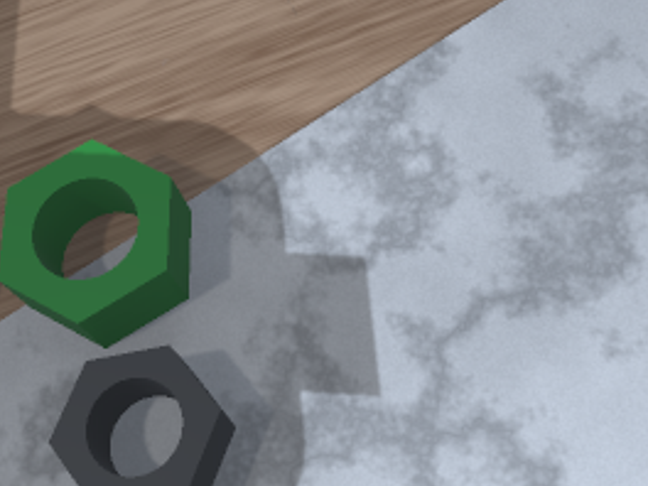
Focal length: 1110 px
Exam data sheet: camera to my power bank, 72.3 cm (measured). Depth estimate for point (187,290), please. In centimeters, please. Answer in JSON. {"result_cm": 25.8}
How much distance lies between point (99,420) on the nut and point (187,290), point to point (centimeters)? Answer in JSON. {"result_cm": 3.7}
